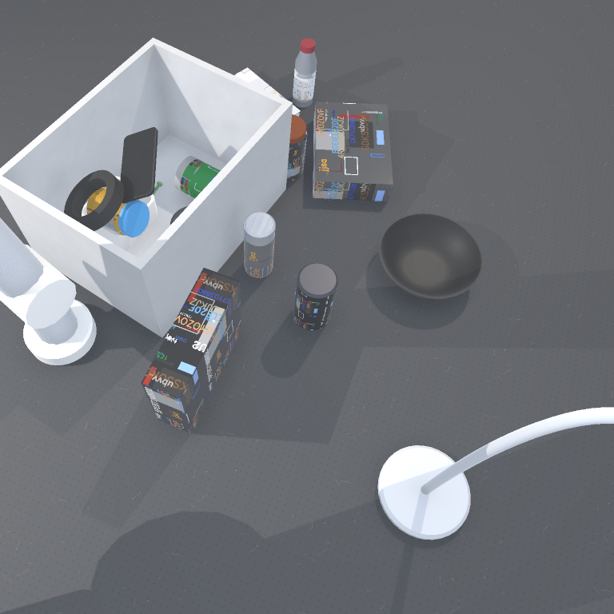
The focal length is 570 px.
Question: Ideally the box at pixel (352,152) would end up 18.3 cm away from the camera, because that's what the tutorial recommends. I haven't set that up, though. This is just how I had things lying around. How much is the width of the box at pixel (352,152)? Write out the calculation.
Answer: Distance ≈ 113.1 cm
Edge pixels: (313, 151), (390, 151)
Span in pixels = 390 − 313 = 77 px
Actual span = distance × span in pixels / focal length = 113.1 × 77 / 570 = 15.3 cm
